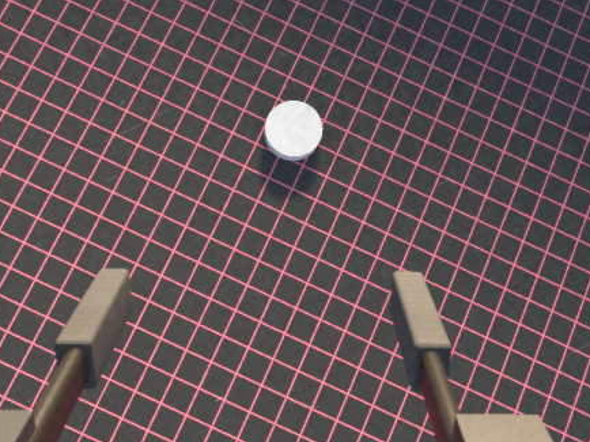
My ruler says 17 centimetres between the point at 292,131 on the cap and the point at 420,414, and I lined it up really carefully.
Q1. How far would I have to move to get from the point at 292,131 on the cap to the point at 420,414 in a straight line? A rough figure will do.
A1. 17 centimetres.

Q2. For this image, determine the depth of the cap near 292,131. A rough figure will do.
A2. 34 centimetres.

